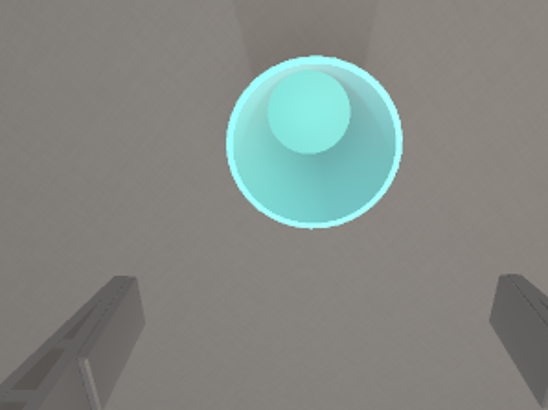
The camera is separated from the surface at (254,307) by 37 cm.
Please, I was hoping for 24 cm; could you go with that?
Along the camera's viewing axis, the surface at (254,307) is 37 cm out.
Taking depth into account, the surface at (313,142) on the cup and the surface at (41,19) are 18 cm apart.
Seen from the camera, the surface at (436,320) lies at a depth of 37 cm.
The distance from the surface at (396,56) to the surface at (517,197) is 14 cm.
